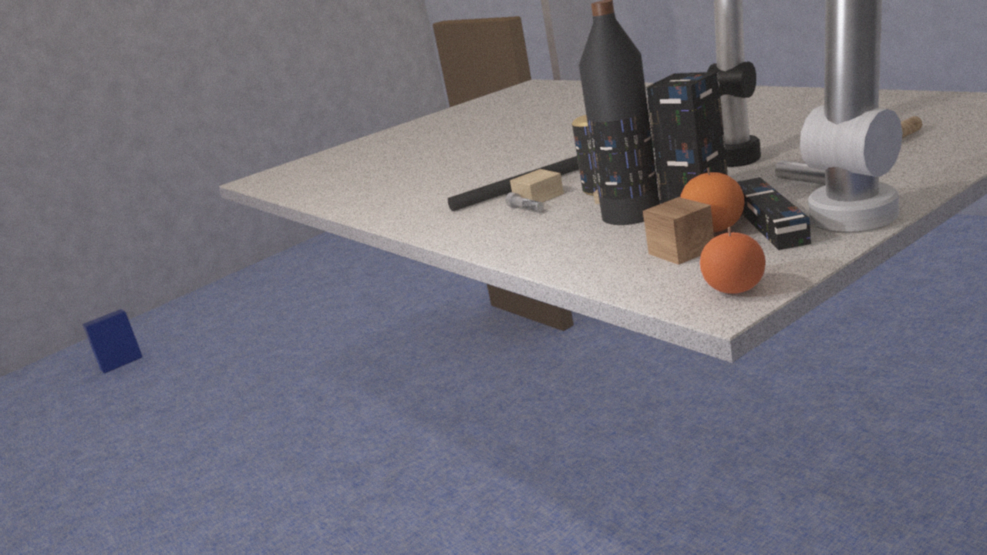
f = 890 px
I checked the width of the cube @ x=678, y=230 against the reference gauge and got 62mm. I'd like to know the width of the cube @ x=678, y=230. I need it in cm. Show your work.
Physical size ~ 6.2 cm (as stated)
There's nothing to calculate: the width is 6.2 cm.
